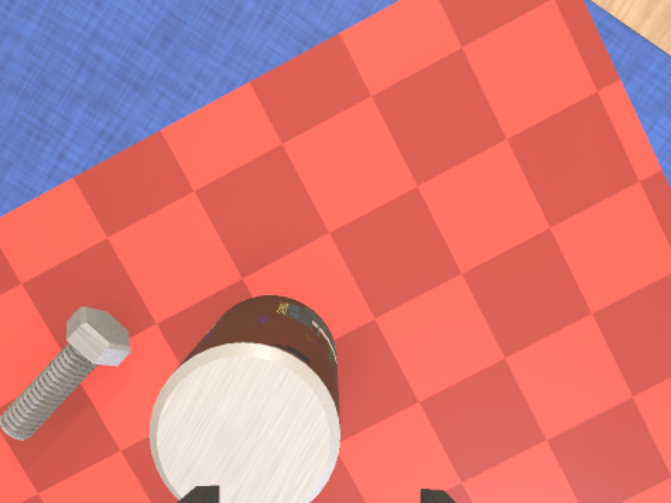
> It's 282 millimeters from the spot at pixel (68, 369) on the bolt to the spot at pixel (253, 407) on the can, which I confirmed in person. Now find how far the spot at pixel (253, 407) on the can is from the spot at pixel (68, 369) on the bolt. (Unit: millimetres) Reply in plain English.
The spot at pixel (68, 369) on the bolt and the spot at pixel (253, 407) on the can are 282 millimeters apart.
